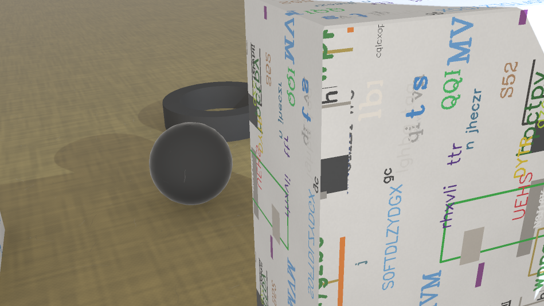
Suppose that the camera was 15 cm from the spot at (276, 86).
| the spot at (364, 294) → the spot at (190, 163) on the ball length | 16.1 cm |
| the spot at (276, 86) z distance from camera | 15 cm |
